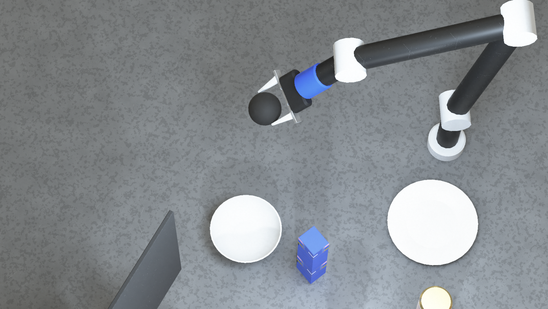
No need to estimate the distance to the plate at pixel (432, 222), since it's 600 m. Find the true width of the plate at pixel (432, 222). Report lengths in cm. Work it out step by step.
600 m can't be right, so I'll go by the picture.
Depth: about 340.2 cm
Endpoints: (387, 222), (477, 222)
Size in the image = 477 - 387 = 90 px
Focal length: about 1640 px
Actual size = depth * size in the image / focal length = 340.2 * 90 / 1640 = 18.7 cm
